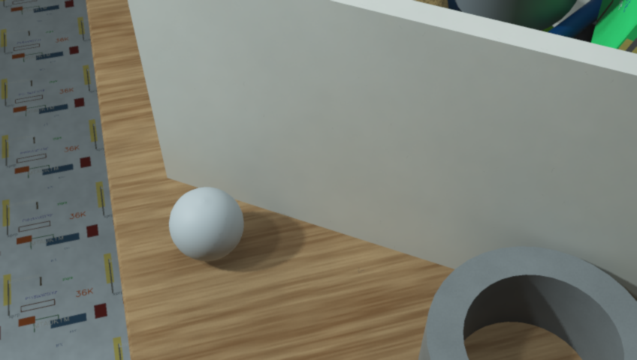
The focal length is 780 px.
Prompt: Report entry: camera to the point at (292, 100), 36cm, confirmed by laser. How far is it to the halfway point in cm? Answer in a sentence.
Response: That would be 18 centimeters.

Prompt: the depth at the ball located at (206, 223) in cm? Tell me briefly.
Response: 38.4 centimeters.

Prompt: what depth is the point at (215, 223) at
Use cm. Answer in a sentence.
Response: It's 38.5 centimeters away.

